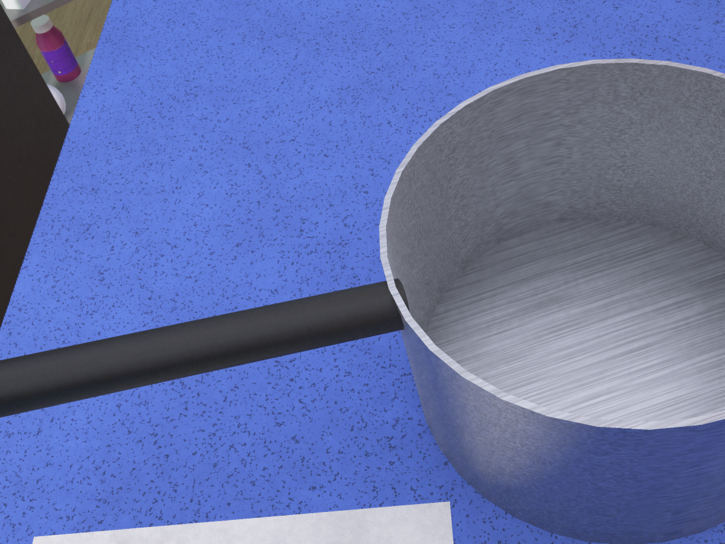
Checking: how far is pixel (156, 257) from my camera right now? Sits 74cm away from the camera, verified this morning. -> 74cm
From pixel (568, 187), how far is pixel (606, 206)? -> 3.7cm
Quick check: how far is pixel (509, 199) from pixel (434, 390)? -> 20.5cm
